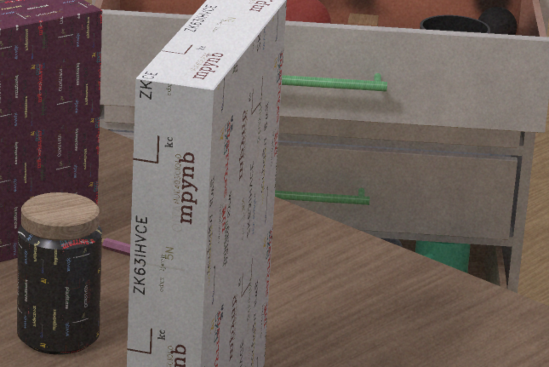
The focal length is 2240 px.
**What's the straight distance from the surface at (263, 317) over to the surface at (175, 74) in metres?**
0.3

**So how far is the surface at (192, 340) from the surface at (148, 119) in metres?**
0.16

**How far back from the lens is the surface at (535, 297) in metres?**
3.31

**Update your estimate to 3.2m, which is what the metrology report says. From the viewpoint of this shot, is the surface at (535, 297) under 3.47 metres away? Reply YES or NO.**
YES

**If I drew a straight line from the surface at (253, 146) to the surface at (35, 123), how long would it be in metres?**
0.31

